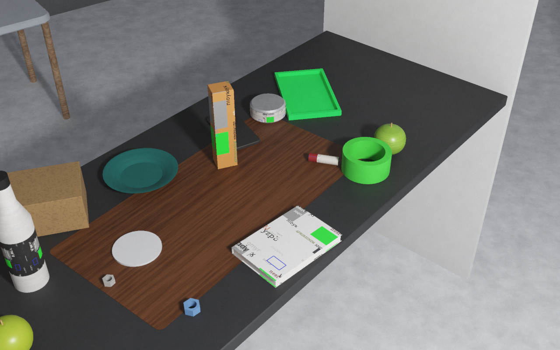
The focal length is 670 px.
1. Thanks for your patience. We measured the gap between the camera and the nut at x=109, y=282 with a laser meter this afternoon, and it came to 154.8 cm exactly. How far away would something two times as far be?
309.6 cm
